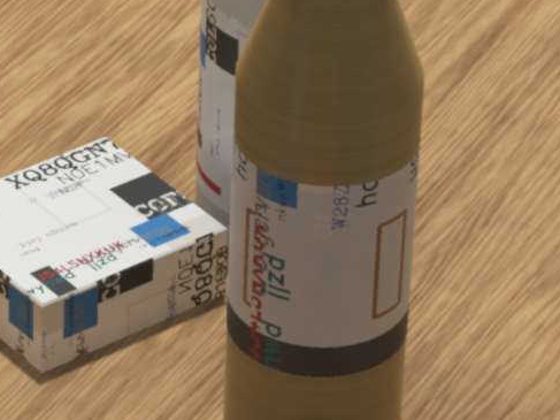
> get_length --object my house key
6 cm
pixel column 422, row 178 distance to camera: 141 cm
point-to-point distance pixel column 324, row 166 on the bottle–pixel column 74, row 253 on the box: 14.8 cm
